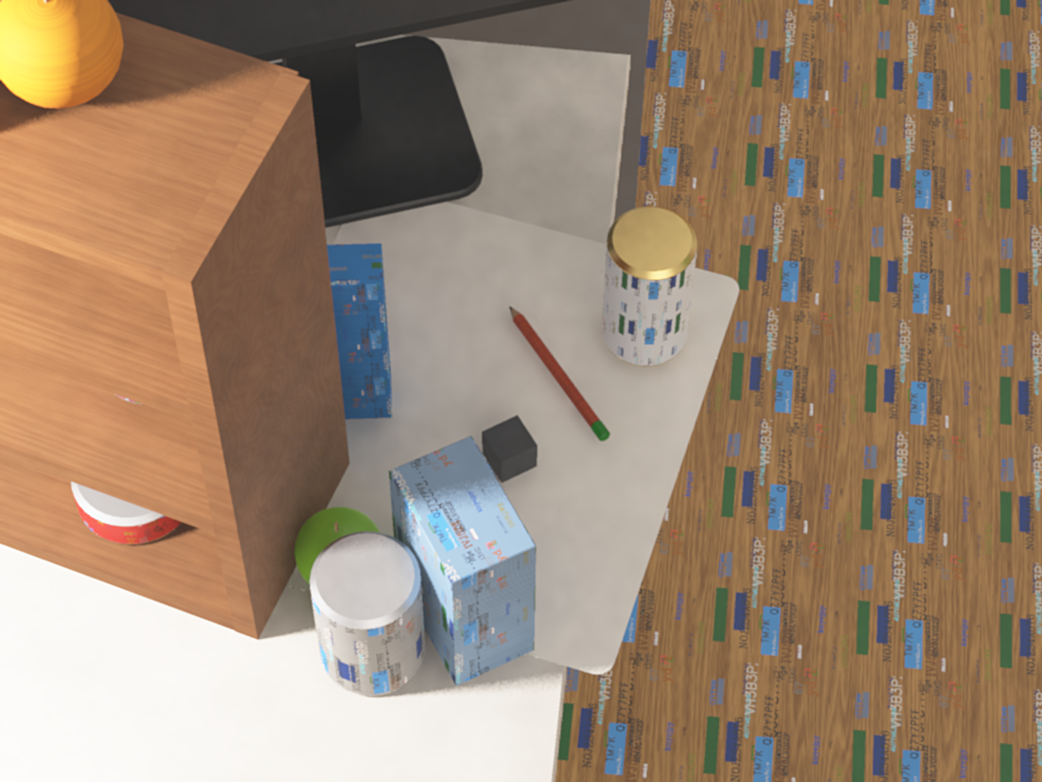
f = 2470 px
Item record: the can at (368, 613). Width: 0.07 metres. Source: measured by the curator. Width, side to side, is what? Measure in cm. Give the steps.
Real span ≈ 7.0 cm (your figure)
There's nothing to calculate: the width is 7.0 cm.
